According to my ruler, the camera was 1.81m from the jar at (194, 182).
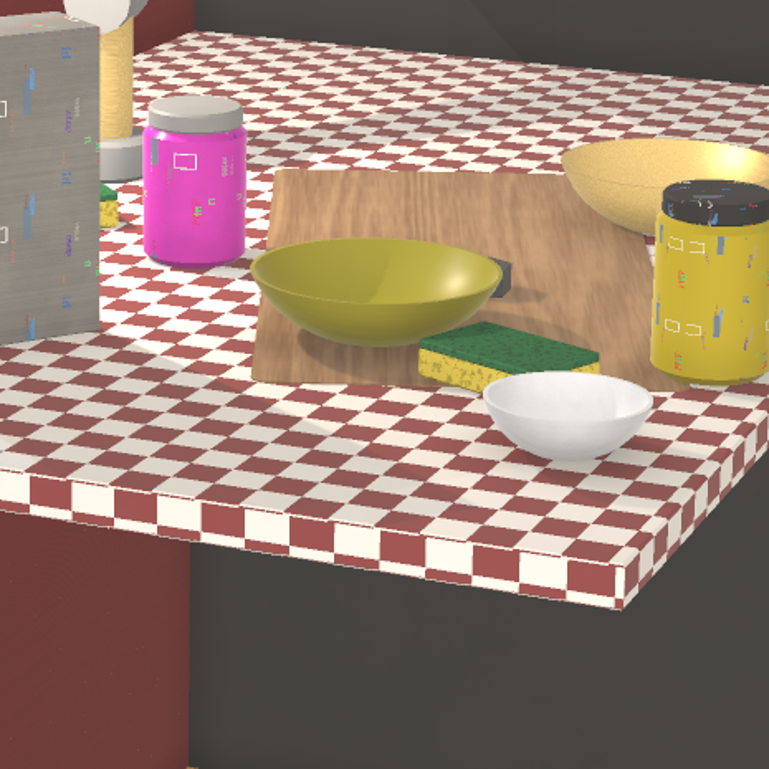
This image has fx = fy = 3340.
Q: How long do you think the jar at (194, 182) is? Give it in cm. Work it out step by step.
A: Depth = 181.0 cm (given)
Endpoints: (194, 96), (194, 267)
Apparent span = 267 - 96 = 171 px
Real span = depth * apparent span / focal length = 181.0 * 171 / 3340 = 9.3 cm
